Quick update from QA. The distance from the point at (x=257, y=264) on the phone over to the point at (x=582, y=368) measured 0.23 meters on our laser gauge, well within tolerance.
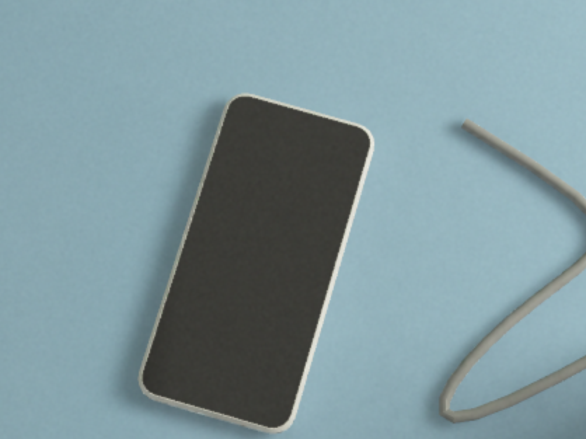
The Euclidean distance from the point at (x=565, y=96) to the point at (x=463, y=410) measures 0.238 meters.
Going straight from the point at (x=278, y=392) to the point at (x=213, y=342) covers 0.054 meters.
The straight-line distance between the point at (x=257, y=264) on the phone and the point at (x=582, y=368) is 0.23 meters.
